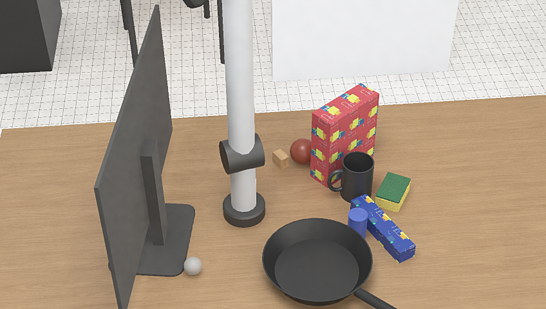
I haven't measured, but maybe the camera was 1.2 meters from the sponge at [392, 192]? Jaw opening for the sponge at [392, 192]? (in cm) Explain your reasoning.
Distance ≈ 200.6 cm
Edges: (380, 185), (404, 197)
Size in the image = sqrt((404 - 380)^2 + (197 - 185)^2) = 27 px
Focal length ≈ 850 px
Real size = distance * size in the image / focal length = 200.6 * 27 / 850 = 6.4 cm
